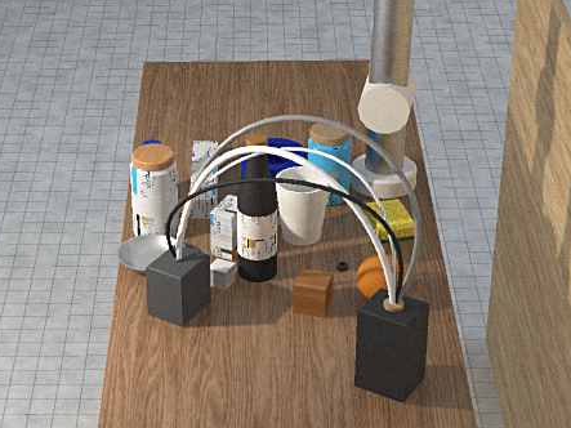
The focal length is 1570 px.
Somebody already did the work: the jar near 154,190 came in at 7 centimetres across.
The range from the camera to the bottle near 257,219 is 226 centimetres.
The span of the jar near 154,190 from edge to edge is 7 centimetres.
